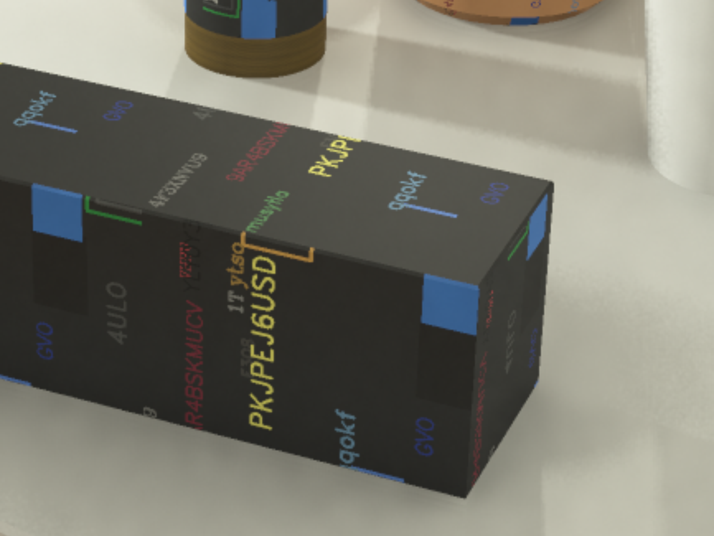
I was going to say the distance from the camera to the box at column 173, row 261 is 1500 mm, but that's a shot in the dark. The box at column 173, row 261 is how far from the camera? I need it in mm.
The box at column 173, row 261 sits about 710 mm away.
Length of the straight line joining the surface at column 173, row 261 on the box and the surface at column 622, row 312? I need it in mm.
Somewhere around 152 mm.
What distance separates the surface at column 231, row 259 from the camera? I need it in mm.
703 mm.
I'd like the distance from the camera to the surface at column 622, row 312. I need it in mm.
Close to 795 mm.
